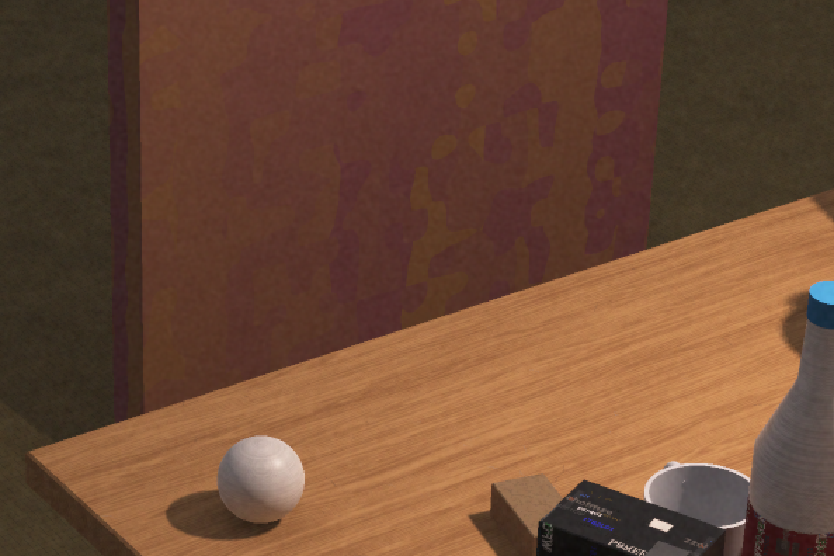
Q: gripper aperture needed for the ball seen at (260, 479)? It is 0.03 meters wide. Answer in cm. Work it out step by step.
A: Actual span ~ 3.0 cm, as given
There's nothing to calculate: the width is 3.0 cm.
